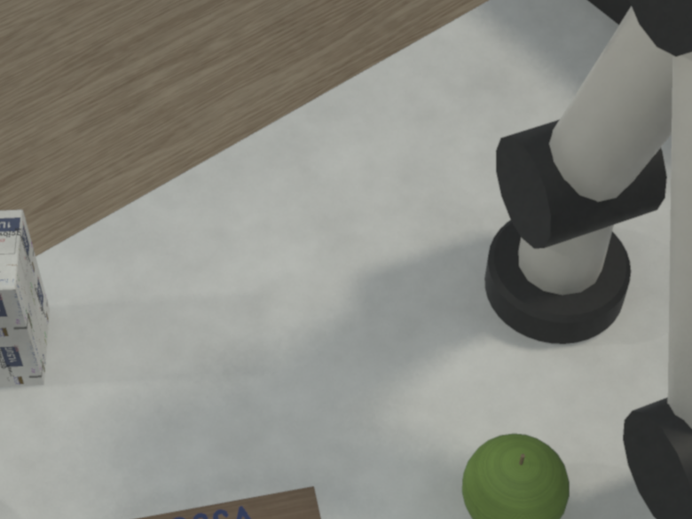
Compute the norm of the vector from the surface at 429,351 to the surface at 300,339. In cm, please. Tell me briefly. It's about 9.4 cm.
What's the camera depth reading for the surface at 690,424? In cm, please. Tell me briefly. Roughly 81.2 cm.
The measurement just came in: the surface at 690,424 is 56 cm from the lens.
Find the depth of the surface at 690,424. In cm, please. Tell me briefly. It's 56 cm away.
